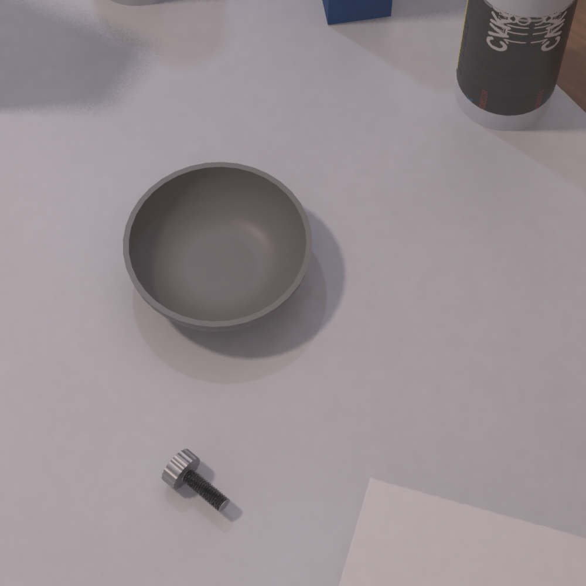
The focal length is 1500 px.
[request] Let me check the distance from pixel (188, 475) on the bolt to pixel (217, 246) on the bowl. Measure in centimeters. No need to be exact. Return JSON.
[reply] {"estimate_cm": 13}
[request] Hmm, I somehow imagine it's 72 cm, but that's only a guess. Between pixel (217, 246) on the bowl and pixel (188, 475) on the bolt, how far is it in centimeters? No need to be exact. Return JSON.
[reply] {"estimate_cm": 13}
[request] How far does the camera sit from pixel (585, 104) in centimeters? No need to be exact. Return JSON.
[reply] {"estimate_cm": 84}
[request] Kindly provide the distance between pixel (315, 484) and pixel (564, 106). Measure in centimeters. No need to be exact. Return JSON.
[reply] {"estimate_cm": 26}
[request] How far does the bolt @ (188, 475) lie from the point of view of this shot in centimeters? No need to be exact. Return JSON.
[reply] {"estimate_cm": 72}
